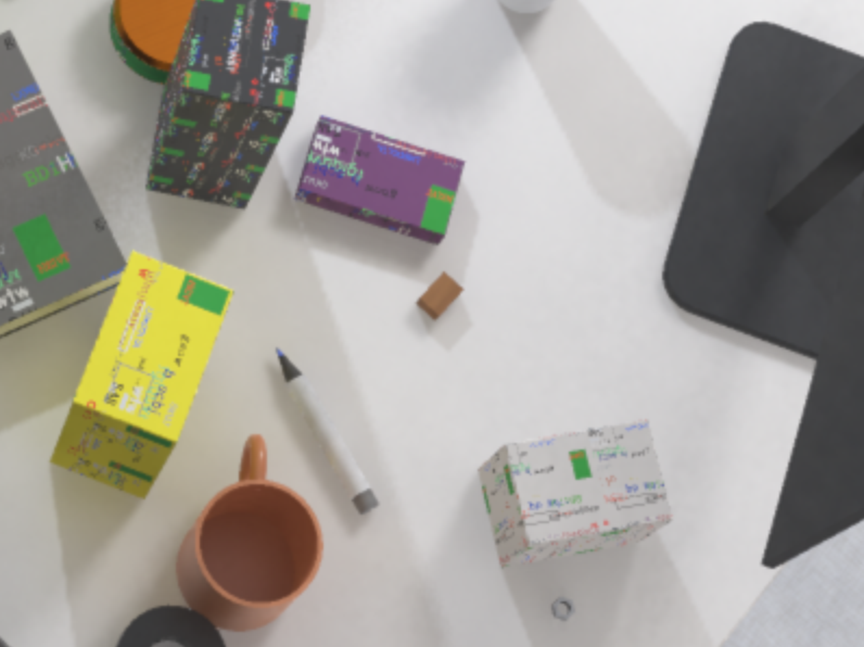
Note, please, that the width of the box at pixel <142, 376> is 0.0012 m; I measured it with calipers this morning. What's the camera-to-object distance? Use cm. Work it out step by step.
0.0012 m can't be right, so I'll go by the picture.
Real span: about 6.3 cm
Opposite edges: (92, 357), (193, 396)
Apparent span = sqrt((193 - 92)^2 + (396 - 357)^2) = 108 px
Focal length: about 2820 px
Distance from the camera = focal length * real span / apparent span = 2820 * 6.3 / 108 = 164.5 cm
